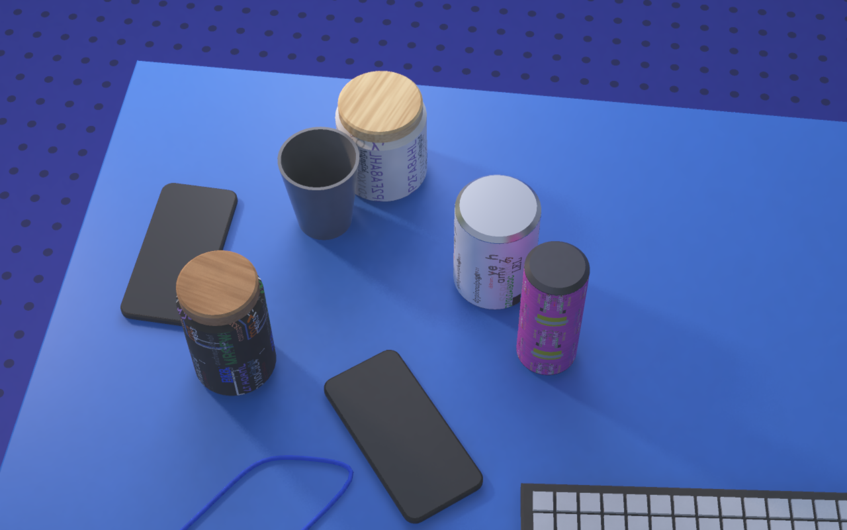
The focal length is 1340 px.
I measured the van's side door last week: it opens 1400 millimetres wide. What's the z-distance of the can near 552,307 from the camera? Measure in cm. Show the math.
True size ≈ 5.2 cm
Endpoints: (520, 304), (583, 311)
Size in the image = √((583 − 520)² + (311 − 304)²) = 63 px
Depth = focal length × true size ÷ size in the image = 1340 × 5.2 ÷ 63 = 110.6 cm
